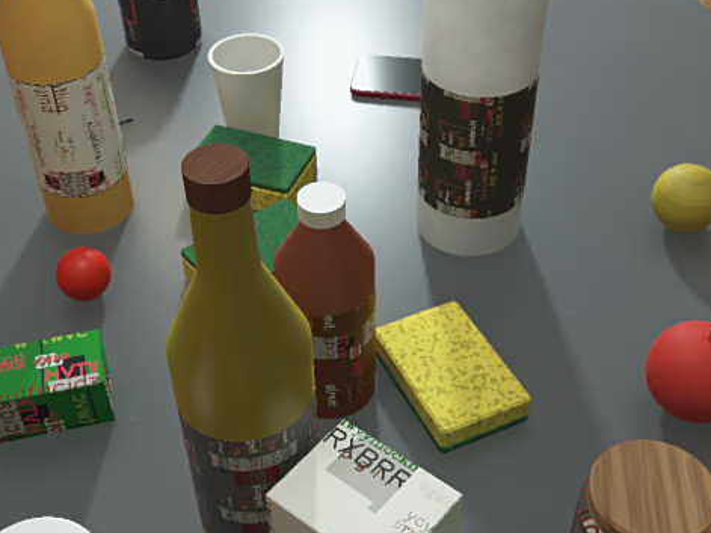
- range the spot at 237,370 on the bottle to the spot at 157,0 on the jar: 25 in.
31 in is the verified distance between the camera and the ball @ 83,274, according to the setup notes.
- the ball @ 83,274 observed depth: 31 in.
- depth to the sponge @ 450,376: 28 in.
